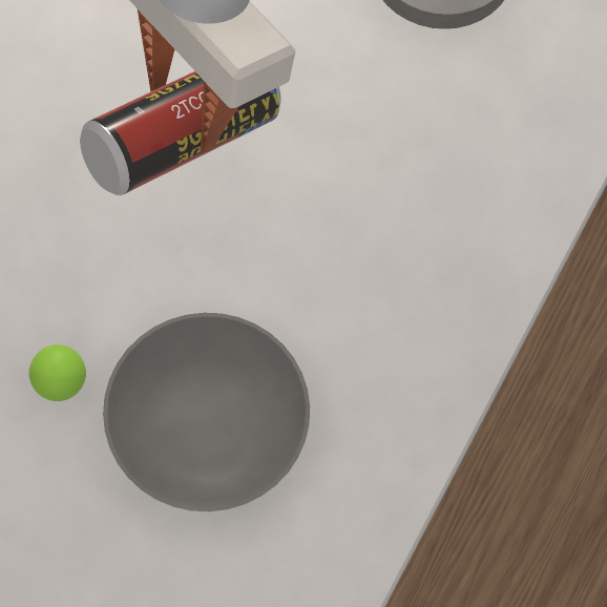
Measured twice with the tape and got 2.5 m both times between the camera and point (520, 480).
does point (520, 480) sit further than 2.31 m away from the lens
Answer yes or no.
Yes
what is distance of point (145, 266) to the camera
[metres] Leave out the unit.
1.72
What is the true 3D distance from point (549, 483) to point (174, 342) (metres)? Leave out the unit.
0.95
